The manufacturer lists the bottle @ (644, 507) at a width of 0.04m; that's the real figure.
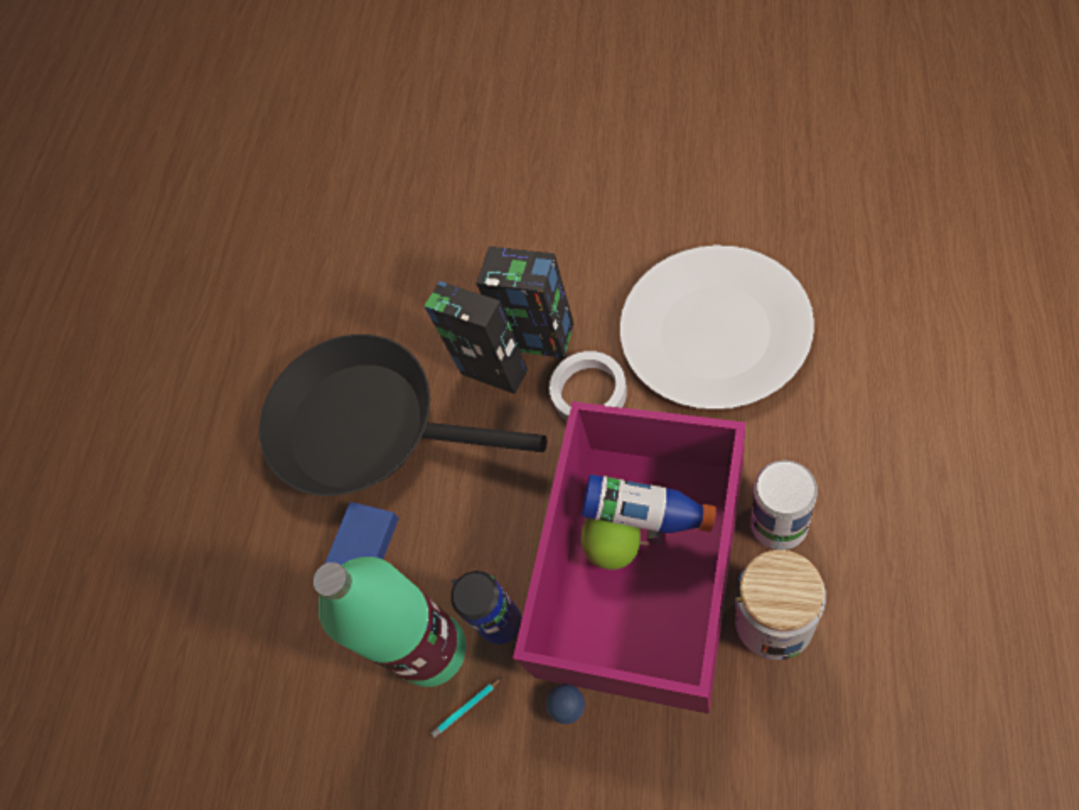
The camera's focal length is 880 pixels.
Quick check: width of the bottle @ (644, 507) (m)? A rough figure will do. For the bottle @ (644, 507), the width is 0.04m.
